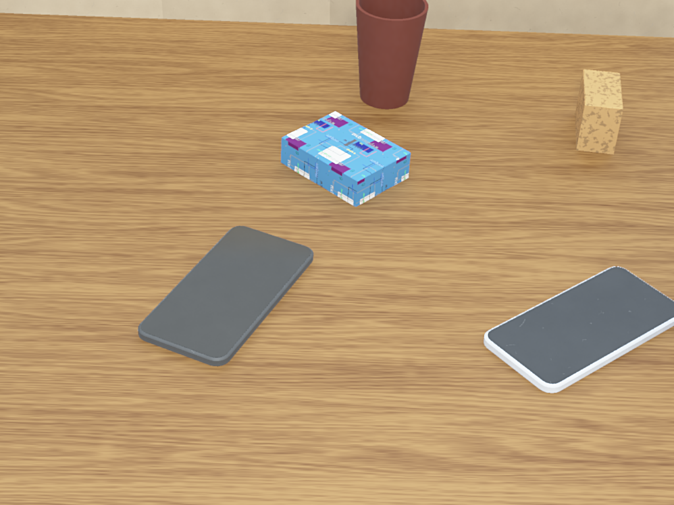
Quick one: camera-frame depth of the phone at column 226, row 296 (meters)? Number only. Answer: 0.986
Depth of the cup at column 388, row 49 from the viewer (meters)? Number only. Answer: 1.188
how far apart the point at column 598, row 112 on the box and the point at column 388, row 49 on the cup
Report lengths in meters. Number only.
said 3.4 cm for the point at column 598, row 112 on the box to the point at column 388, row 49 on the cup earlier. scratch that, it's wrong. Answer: 0.197
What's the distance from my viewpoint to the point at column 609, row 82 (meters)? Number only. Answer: 1.197
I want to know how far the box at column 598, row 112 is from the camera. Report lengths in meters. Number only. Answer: 1.165
